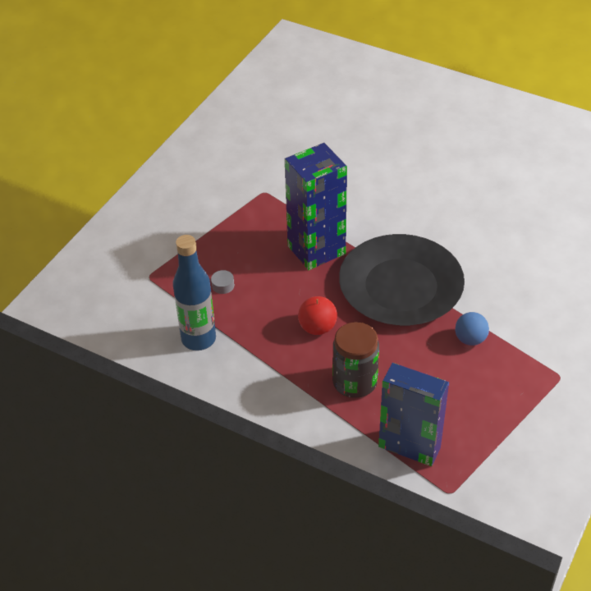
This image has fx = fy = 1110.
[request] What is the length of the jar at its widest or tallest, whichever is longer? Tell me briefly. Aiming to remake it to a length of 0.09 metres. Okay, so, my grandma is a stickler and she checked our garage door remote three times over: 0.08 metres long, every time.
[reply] Along its longest axis, the jar measures 0.12 metres.
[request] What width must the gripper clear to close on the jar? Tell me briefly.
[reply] The jar measures 0.07 metres across.
